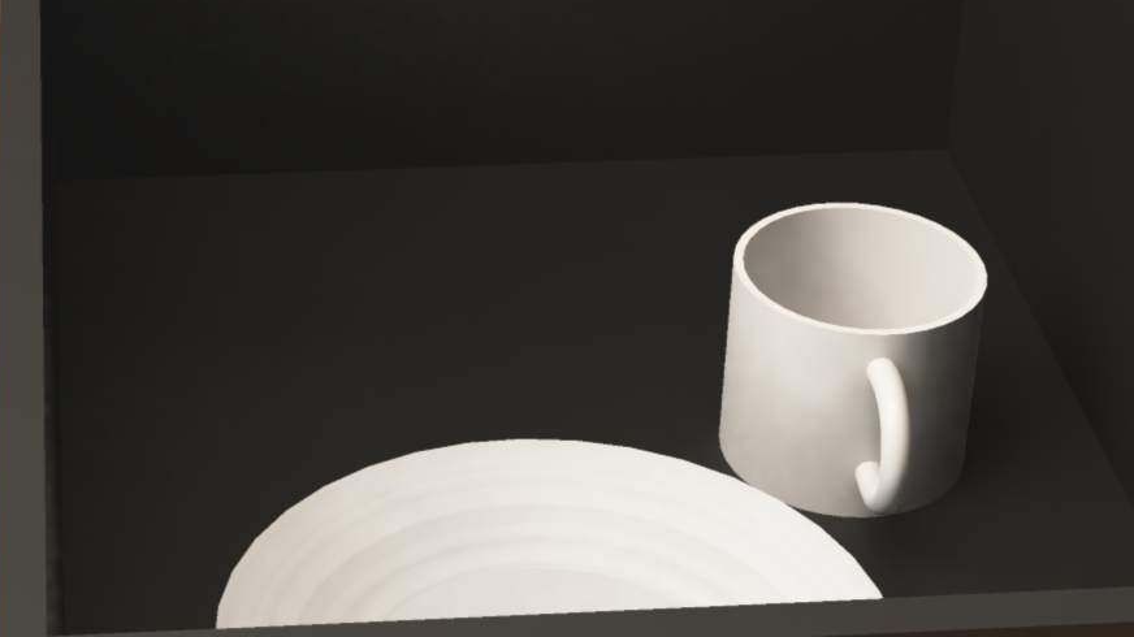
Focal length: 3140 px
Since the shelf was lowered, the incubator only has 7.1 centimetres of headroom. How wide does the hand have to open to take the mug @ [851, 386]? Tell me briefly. Just about 8.5 centimetres.
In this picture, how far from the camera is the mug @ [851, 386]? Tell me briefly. The camera is 107 centimetres from the mug @ [851, 386].
